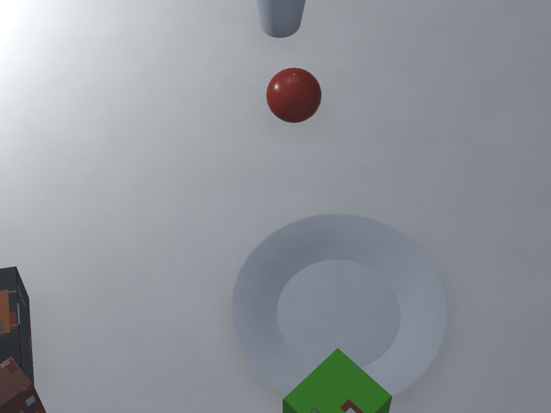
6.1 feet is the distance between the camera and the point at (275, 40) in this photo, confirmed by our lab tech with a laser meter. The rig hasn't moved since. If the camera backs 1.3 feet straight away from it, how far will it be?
7.4 feet
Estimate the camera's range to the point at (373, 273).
around 5.3 feet
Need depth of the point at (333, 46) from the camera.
around 6.1 feet
